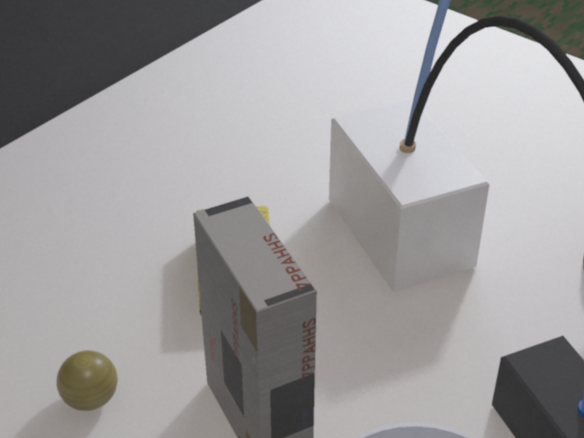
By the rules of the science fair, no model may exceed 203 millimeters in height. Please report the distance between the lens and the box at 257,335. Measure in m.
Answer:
0.589 meters
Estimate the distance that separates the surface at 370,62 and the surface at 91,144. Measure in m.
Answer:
0.316 meters
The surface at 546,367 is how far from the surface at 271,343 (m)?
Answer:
0.209 meters
